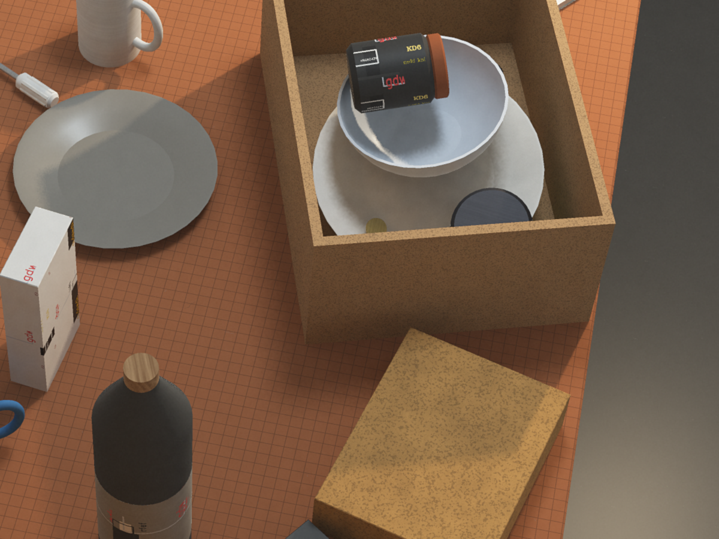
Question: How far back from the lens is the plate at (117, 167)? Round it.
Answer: 8 feet

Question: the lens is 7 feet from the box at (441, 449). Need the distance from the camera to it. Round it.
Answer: 7 feet

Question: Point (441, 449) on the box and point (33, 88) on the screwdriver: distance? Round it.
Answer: 2 feet

